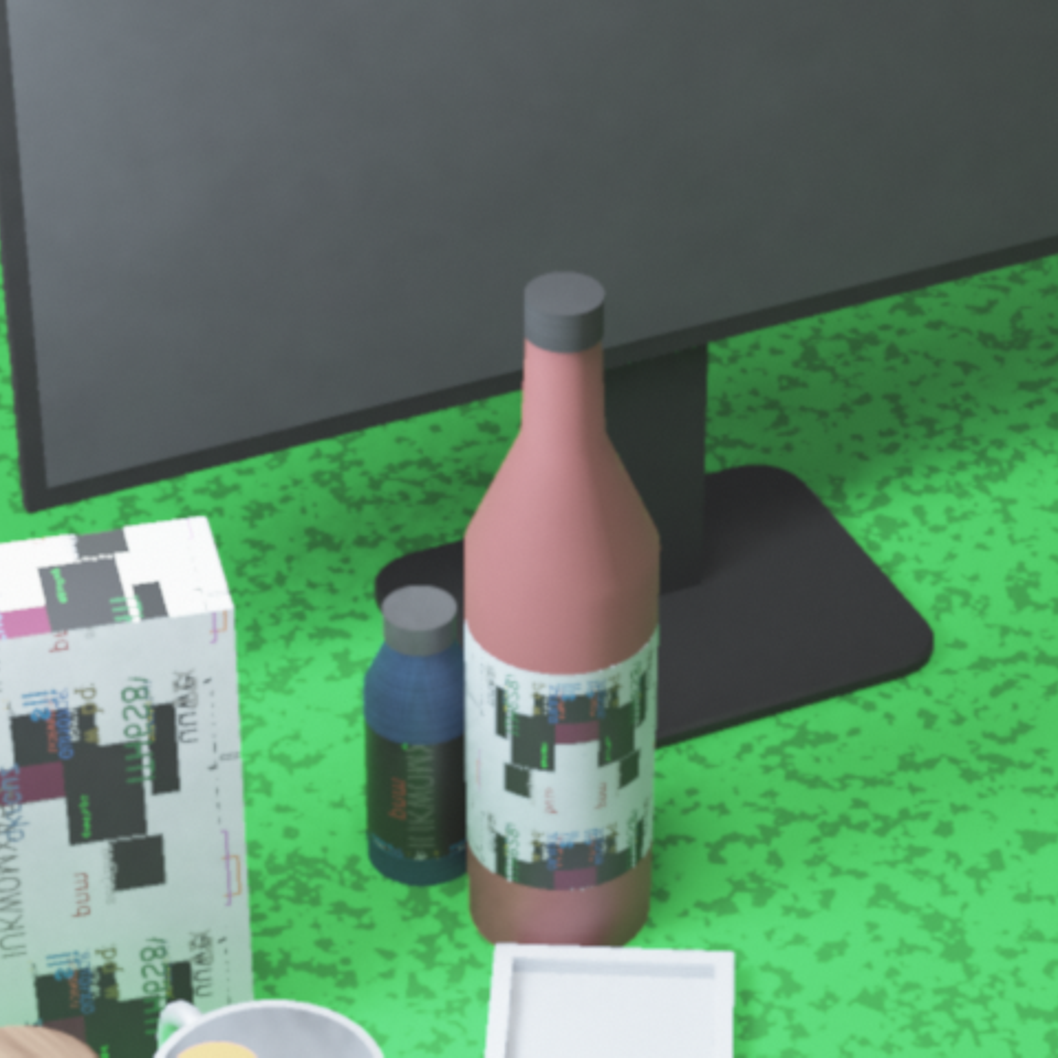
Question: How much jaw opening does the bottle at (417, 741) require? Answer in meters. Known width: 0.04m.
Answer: 0.04m

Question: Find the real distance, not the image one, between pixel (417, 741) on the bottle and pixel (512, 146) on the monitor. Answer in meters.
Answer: 0.23m

